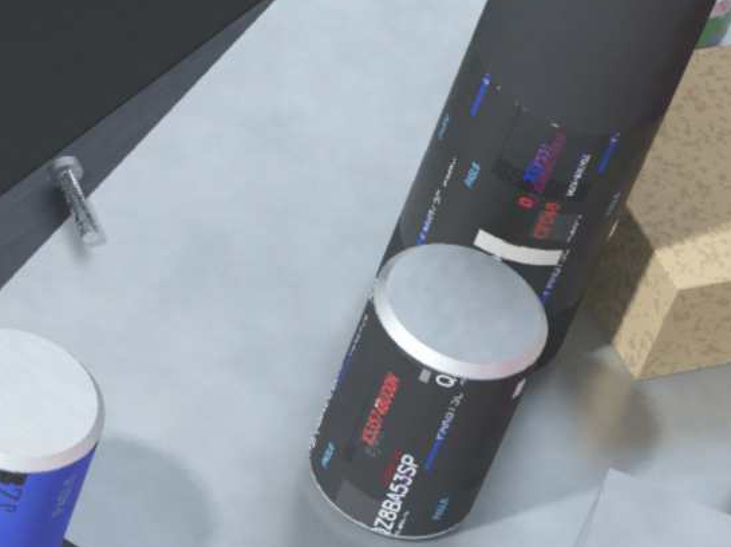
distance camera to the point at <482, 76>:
6.6 feet.
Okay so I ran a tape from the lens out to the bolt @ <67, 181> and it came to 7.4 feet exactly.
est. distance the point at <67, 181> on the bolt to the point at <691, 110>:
1 foot.
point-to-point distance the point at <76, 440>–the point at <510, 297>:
0.8 feet.
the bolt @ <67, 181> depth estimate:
7.4 feet.
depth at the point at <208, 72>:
7.7 feet.
